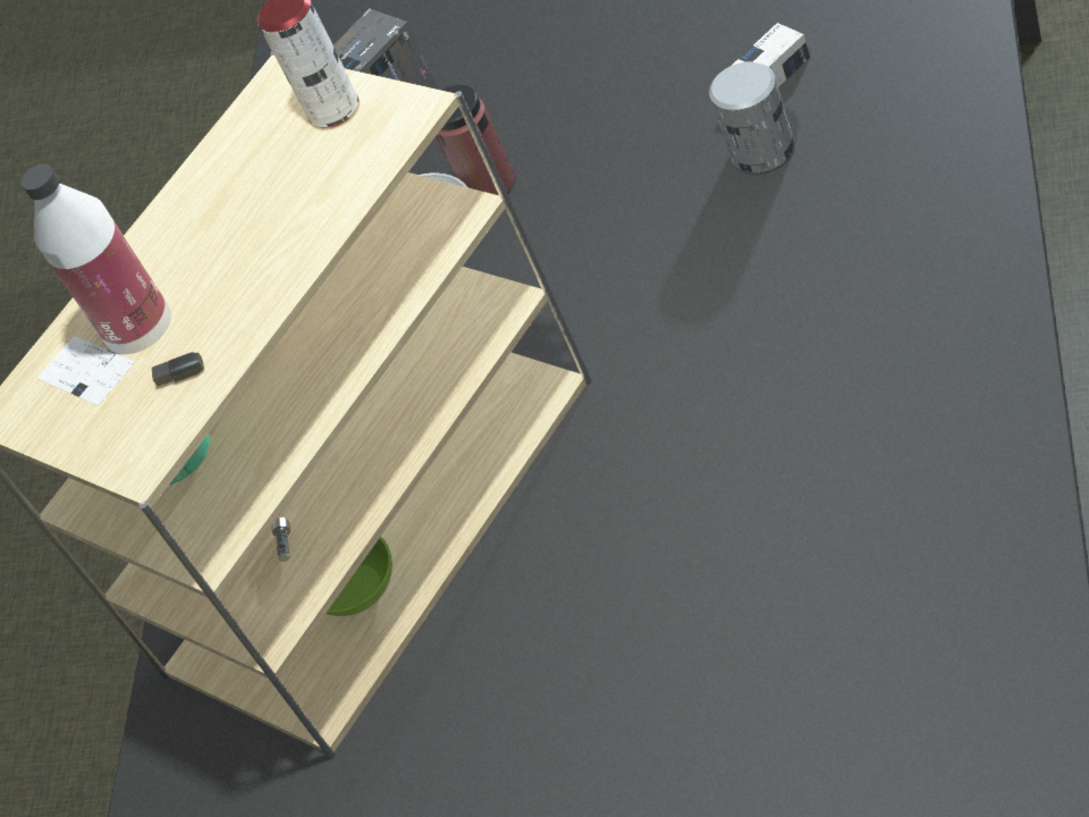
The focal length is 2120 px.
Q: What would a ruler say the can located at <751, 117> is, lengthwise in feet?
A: 0.4
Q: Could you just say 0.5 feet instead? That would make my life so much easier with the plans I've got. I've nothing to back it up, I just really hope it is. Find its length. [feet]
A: 0.4
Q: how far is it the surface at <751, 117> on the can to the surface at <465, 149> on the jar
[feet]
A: 1.1
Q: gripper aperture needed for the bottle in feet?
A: 0.2
